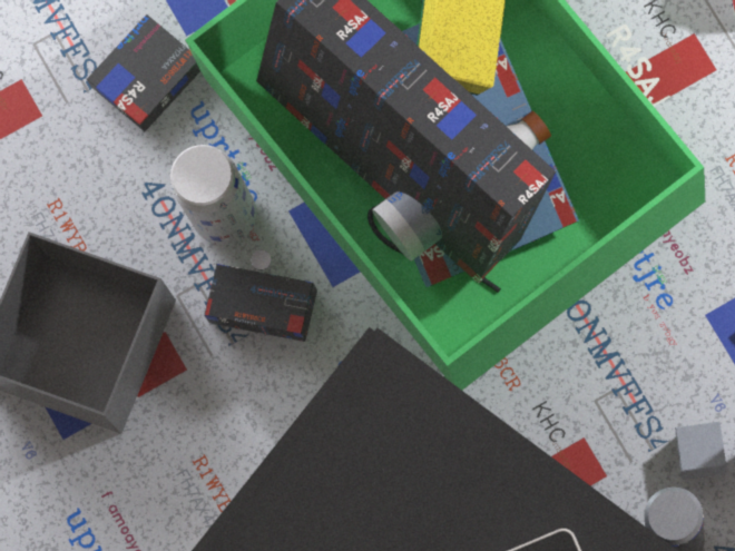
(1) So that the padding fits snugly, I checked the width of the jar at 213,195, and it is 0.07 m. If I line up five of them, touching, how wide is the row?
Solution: 0.35 m
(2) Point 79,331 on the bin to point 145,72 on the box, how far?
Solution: ~0.29 m
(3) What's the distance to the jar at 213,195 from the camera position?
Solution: ~3.49 m
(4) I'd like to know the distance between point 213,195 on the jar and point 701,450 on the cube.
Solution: ~0.58 m
